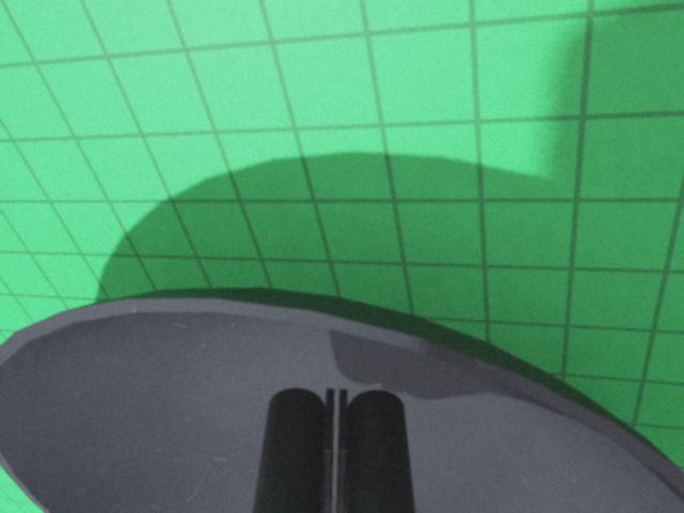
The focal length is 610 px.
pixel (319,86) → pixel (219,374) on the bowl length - 4 in
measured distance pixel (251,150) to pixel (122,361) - 3 in
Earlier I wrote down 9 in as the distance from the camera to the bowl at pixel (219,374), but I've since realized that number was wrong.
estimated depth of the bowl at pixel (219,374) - 6 in
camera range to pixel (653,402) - 5 in
